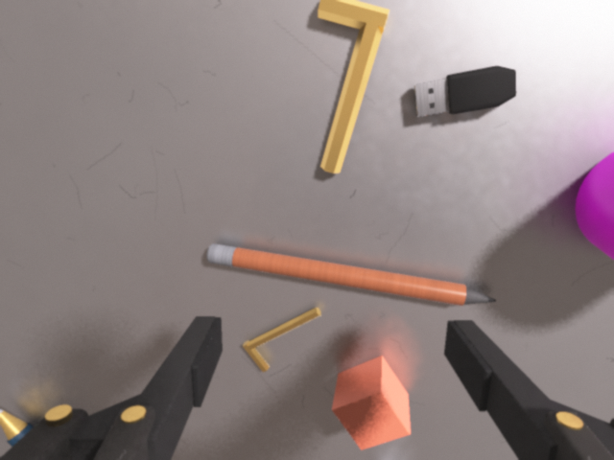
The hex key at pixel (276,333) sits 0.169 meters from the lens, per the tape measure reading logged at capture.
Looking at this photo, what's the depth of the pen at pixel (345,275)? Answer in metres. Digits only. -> 0.149
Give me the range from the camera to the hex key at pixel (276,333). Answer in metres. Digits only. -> 0.169
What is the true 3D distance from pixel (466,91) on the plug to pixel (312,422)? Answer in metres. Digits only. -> 0.157
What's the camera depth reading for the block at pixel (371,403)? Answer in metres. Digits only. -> 0.149
